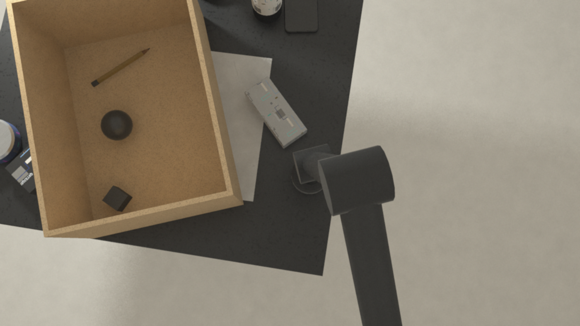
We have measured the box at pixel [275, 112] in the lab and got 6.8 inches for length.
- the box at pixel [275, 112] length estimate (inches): 6.8
